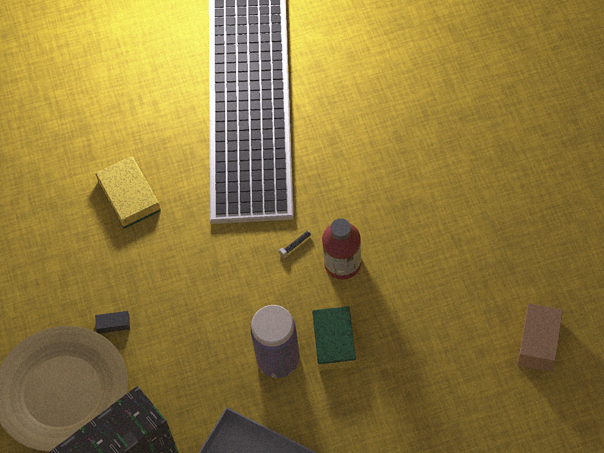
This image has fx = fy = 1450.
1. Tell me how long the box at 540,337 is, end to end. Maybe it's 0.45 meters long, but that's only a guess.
around 0.09 meters
